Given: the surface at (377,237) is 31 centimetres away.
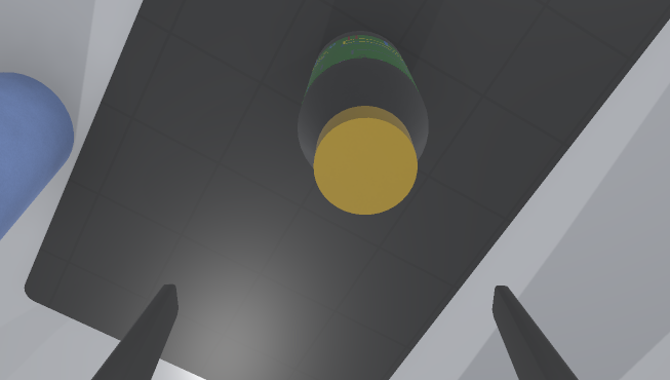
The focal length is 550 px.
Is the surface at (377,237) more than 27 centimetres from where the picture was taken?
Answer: yes
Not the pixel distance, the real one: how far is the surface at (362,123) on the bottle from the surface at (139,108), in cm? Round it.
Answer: 17 centimetres
